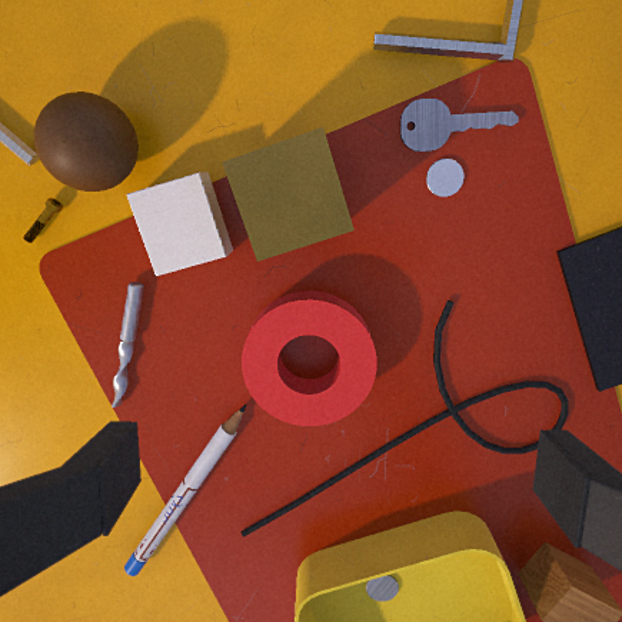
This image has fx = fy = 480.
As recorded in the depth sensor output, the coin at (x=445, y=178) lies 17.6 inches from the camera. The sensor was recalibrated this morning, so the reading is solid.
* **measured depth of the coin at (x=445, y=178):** 17.6 inches
